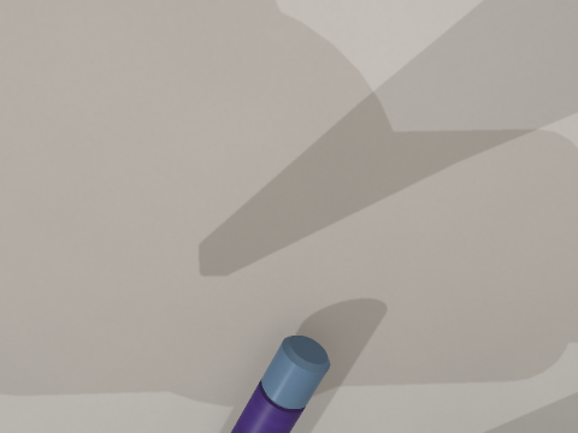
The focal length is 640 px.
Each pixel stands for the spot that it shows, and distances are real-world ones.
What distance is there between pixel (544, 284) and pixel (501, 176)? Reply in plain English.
roughly 2.2cm

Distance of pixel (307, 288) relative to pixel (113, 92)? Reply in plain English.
I'd say 4.5cm.

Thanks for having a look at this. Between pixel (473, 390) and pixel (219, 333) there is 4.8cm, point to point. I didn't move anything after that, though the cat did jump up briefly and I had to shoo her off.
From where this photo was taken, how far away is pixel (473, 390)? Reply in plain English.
It's 11.7cm away.

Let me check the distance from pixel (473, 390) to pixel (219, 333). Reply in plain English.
I get 4.8cm.

